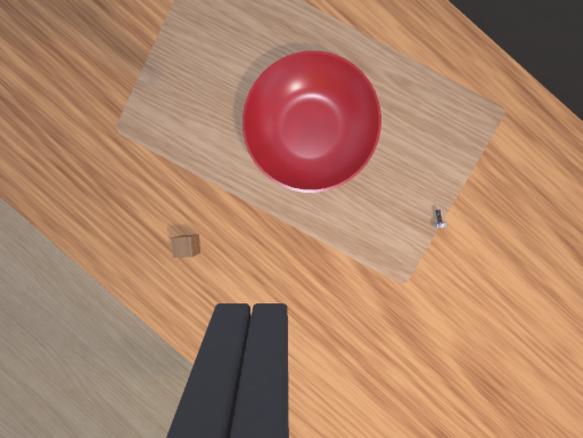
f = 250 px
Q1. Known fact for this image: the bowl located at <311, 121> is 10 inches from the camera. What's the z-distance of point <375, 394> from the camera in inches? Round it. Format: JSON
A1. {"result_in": 11}

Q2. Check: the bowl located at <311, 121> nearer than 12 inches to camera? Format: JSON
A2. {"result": true}

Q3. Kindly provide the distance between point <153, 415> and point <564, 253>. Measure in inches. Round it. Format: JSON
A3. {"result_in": 54}

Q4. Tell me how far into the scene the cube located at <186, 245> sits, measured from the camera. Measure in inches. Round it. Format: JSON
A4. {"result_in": 10}

